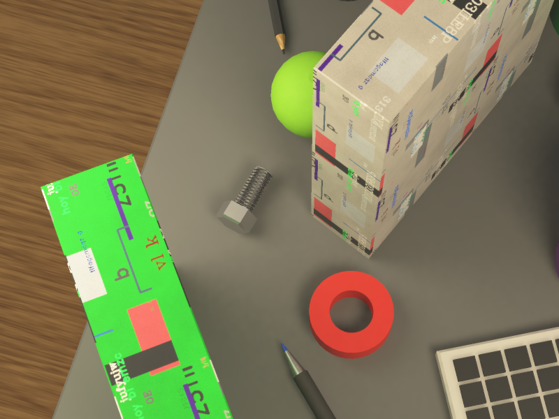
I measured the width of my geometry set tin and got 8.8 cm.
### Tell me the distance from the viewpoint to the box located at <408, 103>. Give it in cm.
74.9

